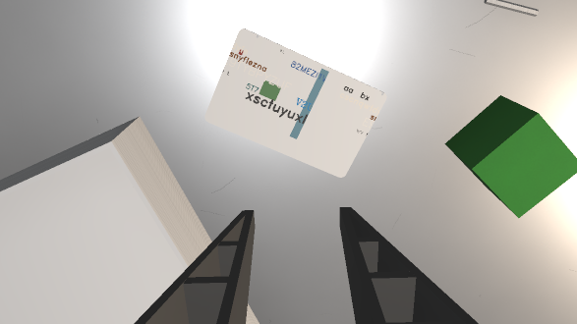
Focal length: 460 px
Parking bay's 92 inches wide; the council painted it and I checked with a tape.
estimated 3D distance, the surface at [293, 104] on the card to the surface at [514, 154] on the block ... 4 inches
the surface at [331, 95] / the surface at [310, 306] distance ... 5 inches
